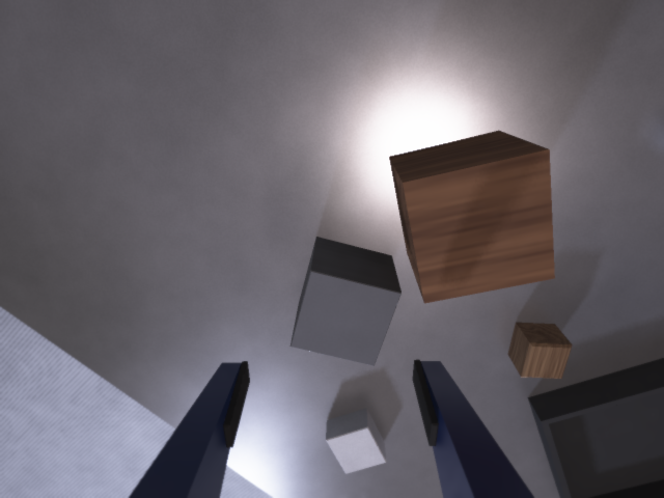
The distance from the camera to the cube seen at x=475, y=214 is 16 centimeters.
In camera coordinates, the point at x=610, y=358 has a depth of 24.8 centimeters.
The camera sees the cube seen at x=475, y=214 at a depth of 16 centimeters.
